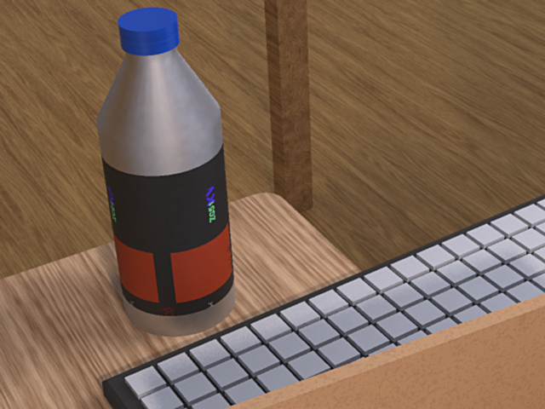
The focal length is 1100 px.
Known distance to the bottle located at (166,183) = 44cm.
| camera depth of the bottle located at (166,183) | 44cm |
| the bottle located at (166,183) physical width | 5cm |
